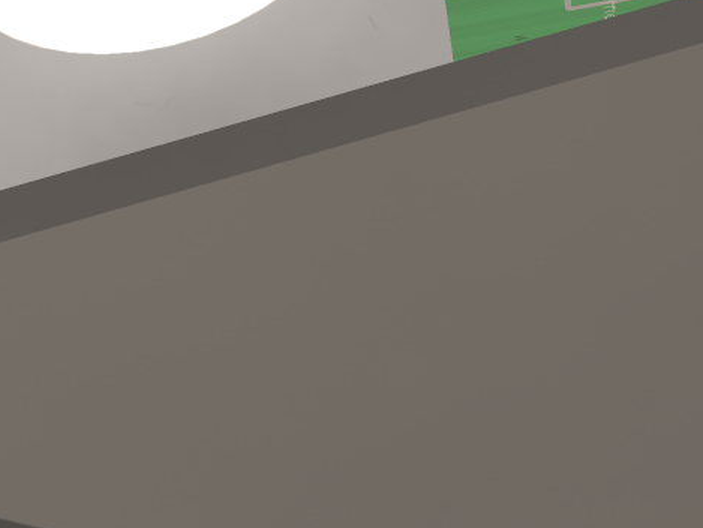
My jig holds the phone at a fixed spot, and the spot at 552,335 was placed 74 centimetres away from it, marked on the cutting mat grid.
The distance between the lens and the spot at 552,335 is 74 centimetres.
